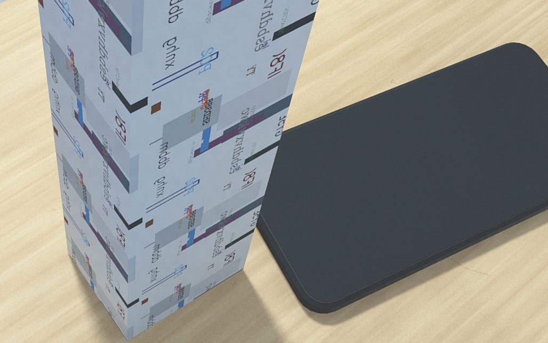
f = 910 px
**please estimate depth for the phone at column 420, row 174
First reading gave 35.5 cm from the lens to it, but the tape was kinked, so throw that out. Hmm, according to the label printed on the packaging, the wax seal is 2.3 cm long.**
35.3 cm.

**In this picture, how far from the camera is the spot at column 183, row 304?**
About 31.9 cm.

